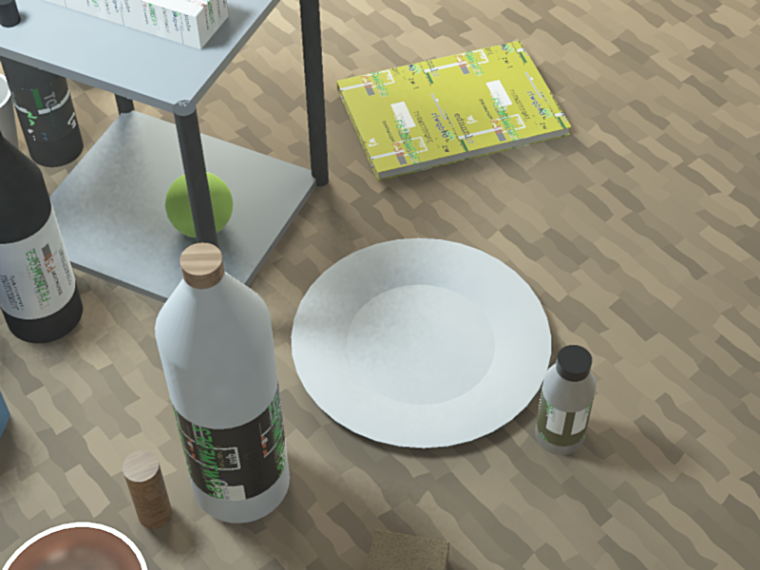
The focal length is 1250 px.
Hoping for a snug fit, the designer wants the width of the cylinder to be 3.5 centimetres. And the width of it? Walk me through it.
Depth ~ 105.7 cm
Endpoints: (131, 494), (165, 484)
Span in the image = sqrt((165 - 131)**2 + (494 - 484)**2) = 35 px
Real span = depth * span in the image / focal length = 105.7 * 35 / 1250 = 3.0 cm
